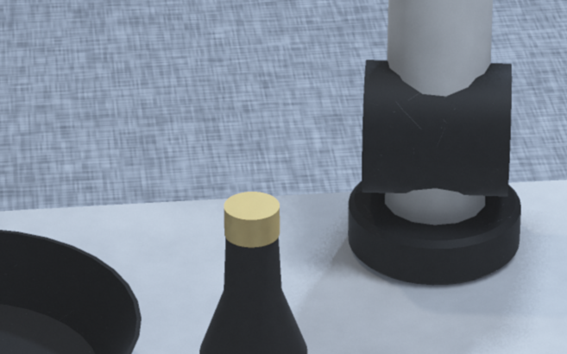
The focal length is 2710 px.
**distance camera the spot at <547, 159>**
About 3.57 m.

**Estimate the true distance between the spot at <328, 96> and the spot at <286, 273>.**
About 1.9 m.

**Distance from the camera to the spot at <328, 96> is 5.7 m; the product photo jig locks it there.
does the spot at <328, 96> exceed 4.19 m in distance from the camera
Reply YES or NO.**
YES.

